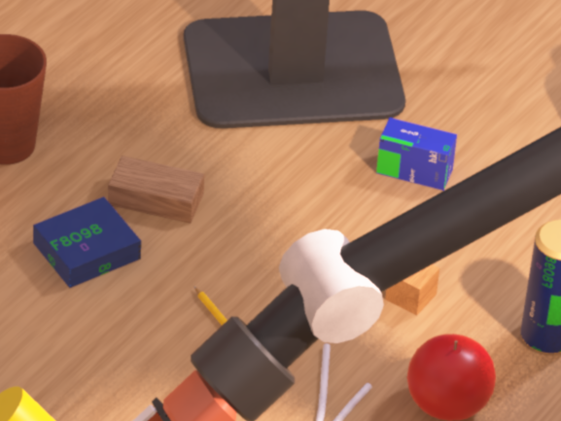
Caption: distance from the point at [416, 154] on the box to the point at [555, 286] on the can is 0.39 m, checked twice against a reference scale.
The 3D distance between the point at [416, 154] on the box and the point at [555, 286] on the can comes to 0.39 m.
